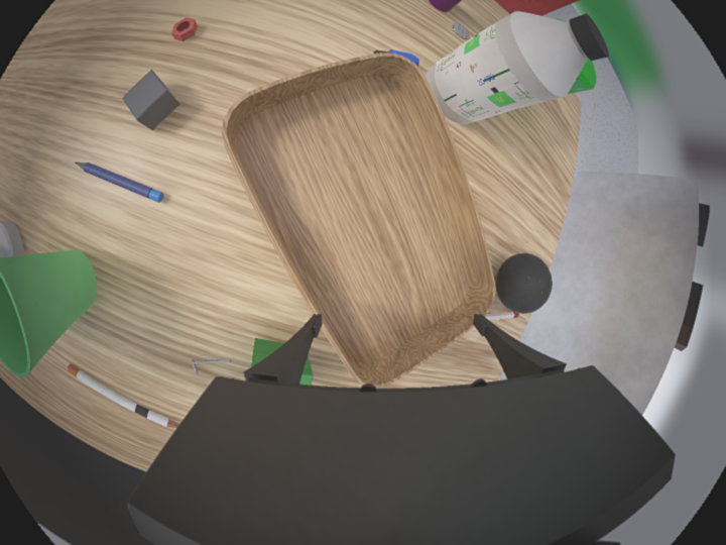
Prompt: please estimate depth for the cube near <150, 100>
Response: 0.099 metres.

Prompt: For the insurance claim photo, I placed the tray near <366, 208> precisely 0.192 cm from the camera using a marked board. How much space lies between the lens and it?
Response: 0.192 cm can't be right. It looks like about 0.192 metres.

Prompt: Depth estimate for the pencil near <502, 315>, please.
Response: 0.267 metres.

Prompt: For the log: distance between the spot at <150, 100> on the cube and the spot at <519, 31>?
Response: 0.237 metres.

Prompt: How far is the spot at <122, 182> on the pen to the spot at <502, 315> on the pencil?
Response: 0.39 metres.

